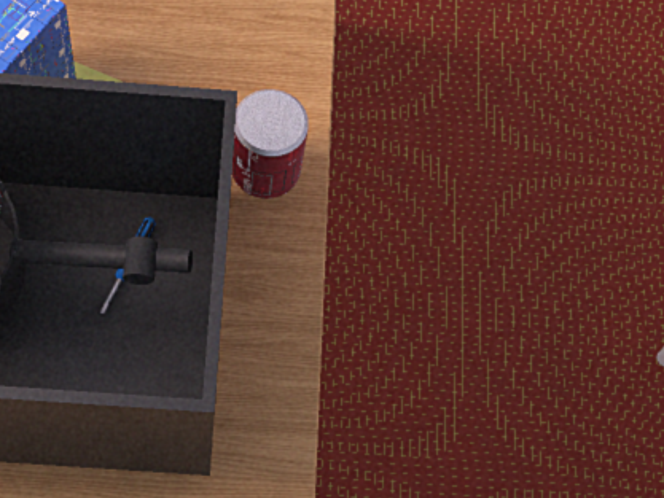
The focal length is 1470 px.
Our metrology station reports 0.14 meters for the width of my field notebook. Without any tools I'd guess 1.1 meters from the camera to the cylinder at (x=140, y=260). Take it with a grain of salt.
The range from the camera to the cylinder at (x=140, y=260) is 1.3 meters.
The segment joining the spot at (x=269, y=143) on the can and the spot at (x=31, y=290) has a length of 0.3 meters.
